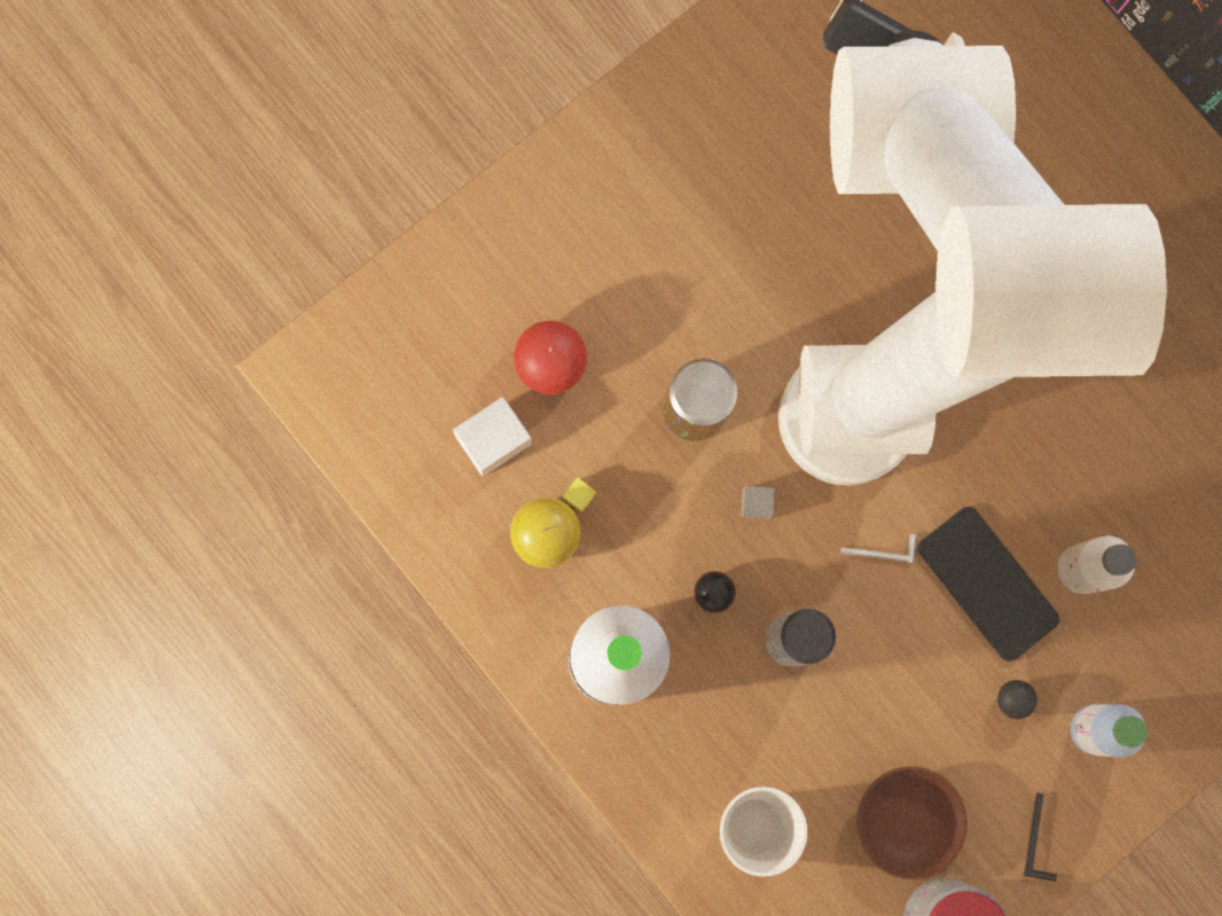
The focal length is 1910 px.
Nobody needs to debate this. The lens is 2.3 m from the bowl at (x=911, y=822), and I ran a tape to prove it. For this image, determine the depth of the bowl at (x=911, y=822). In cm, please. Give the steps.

Distance ≈ 230.0 cm (as stated)
There's nothing to calculate: the depth is 230.0 cm.
